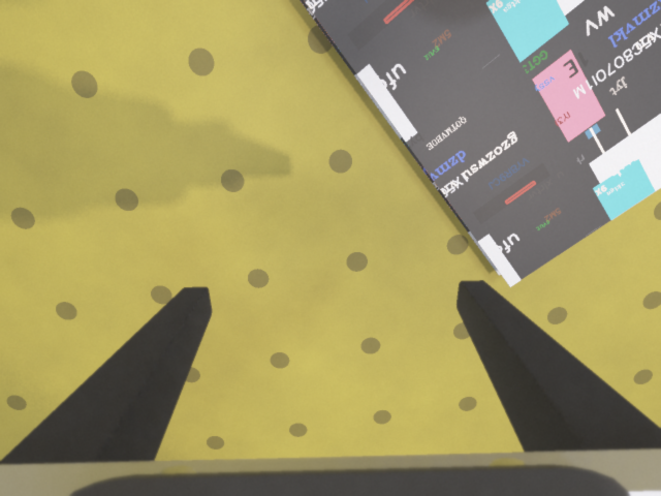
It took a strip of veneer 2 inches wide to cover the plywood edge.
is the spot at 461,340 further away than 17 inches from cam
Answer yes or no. no
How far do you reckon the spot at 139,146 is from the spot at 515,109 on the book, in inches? 7
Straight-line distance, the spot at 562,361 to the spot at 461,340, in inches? 7
